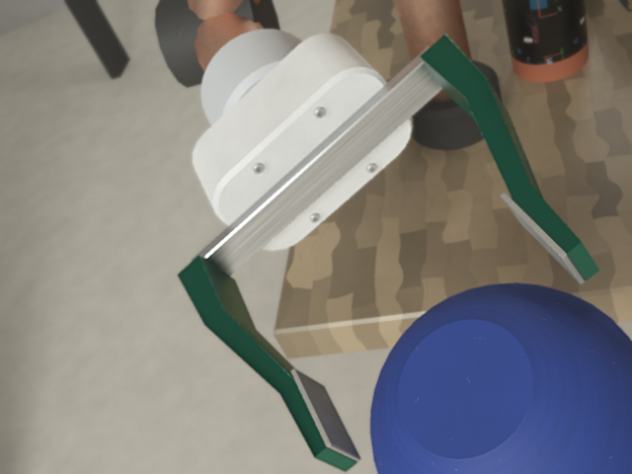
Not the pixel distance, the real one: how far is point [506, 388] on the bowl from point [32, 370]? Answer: Approximately 147 centimetres.
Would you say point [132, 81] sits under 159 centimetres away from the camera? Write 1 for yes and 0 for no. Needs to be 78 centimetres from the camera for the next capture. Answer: 0.
